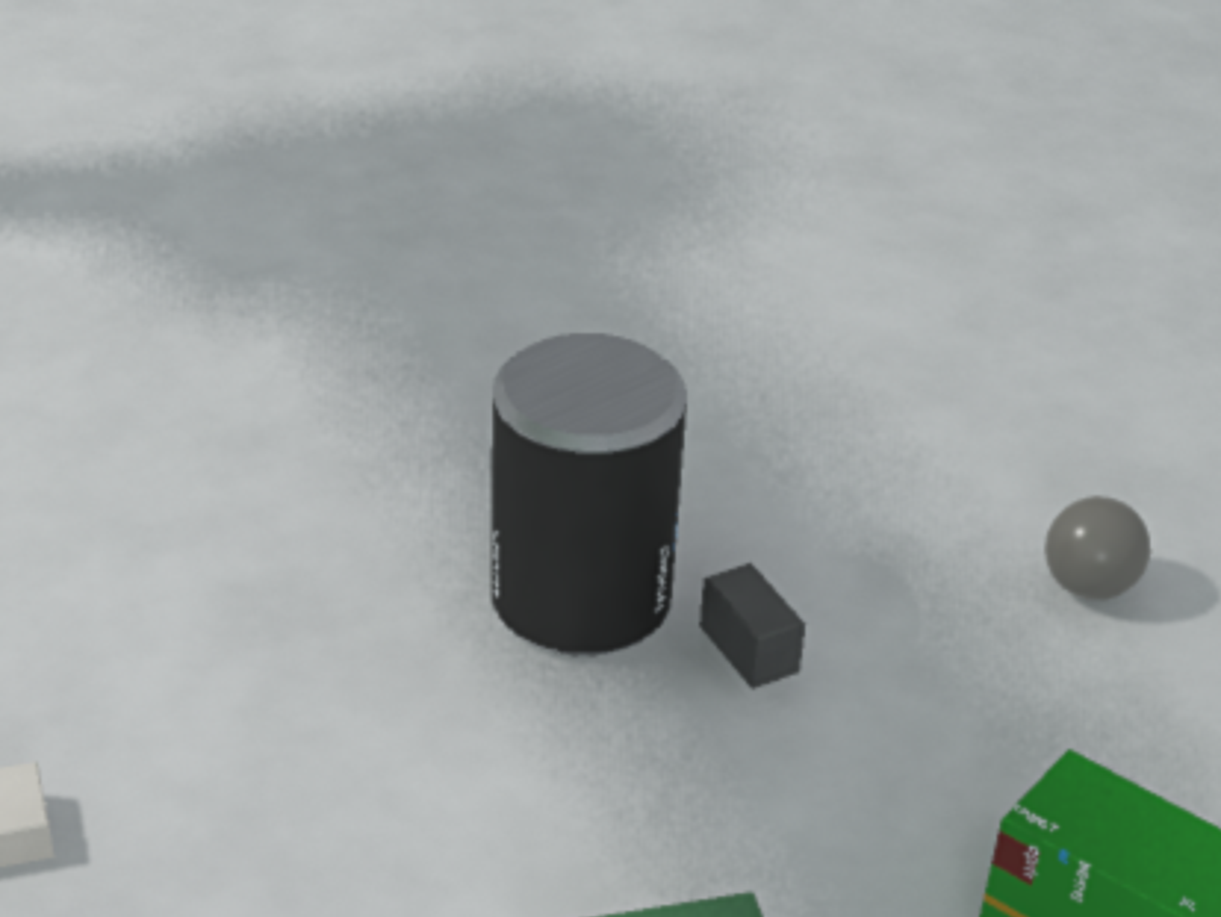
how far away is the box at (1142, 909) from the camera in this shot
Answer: 30.5 inches
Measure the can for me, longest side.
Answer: 4.9 inches
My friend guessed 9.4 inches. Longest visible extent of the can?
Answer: 4.9 inches
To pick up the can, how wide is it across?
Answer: 2.8 inches
